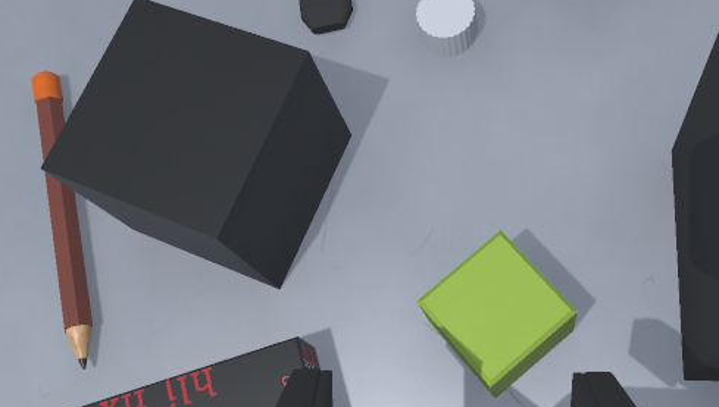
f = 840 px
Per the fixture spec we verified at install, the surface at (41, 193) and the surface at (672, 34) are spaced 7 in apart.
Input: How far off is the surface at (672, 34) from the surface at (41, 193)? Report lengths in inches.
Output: 7 in.
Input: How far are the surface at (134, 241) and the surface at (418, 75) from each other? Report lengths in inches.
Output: 4 in.
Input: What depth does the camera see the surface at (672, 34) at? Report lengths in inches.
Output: 9 in.
